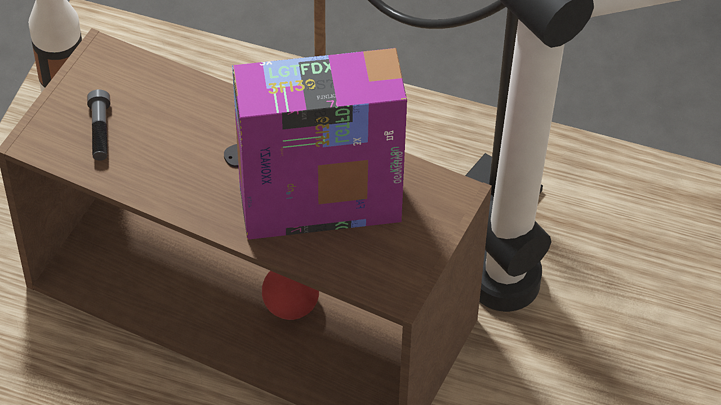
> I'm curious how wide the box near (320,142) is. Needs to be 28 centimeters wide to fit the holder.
Edge to edge, the box near (320,142) spans 16 centimeters.
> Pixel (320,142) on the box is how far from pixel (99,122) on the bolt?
The Euclidean distance from pixel (99,122) on the bolt to pixel (320,142) on the box measures 30 centimeters.
